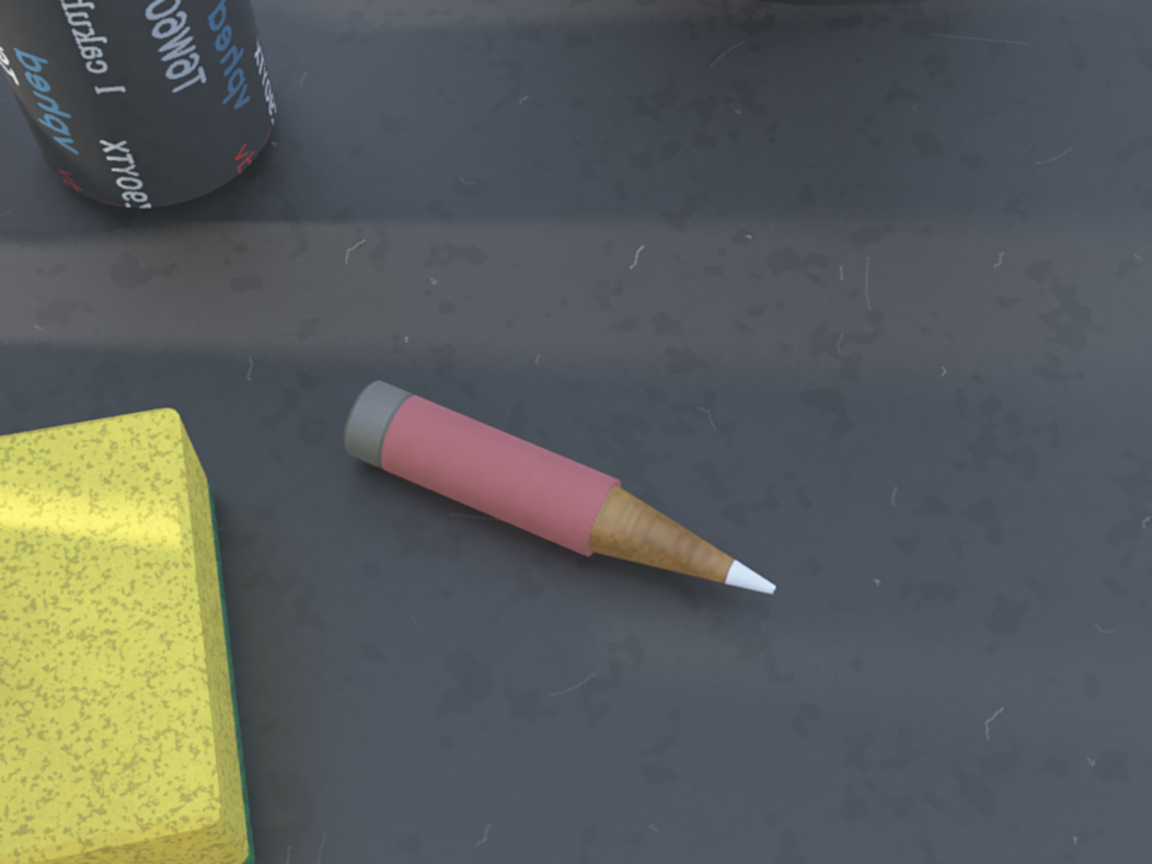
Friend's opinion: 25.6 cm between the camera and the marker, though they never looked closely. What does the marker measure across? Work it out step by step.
Depth: about 37.0 cm
Edge pixels: (546, 538), (577, 463)
Span in the image = sqrt((577 - 546)^2 + (538 - 463)^2) = 81 px
Focal length: about 1670 px
Actual span = depth * span in the image / focal length = 37.0 * 81 / 1670 = 1.8 cm
